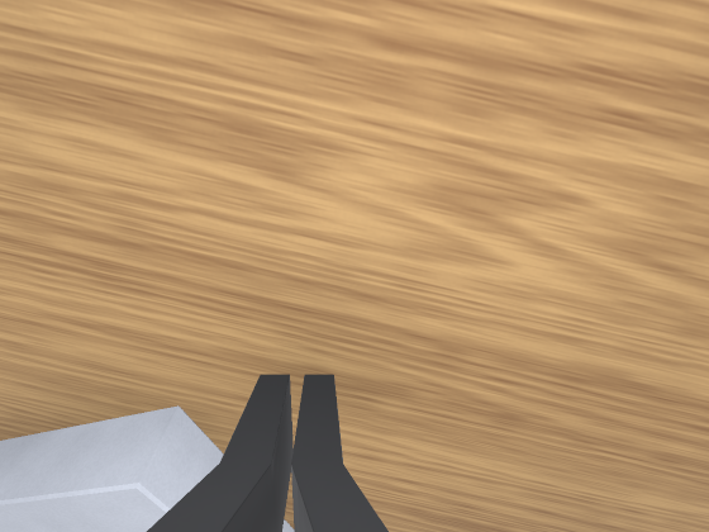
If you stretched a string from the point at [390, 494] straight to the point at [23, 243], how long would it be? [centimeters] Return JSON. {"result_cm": 12.3}
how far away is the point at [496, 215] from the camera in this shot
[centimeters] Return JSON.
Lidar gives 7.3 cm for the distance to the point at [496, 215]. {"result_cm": 7.3}
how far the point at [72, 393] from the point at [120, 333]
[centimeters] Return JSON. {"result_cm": 3.5}
